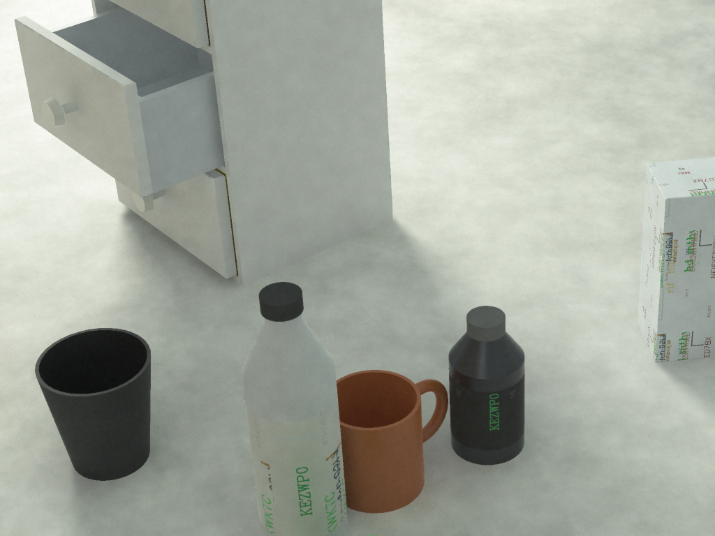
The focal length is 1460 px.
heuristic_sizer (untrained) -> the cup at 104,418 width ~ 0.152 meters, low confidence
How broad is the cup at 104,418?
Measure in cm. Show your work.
Depth ≈ 114.6 cm
Opposite edges: (47, 404), (150, 404)
Apparent size = 150 - 47 = 103 px
Real size = depth · apparent size / focal length = 114.6 · 103 / 1460 = 8.1 cm
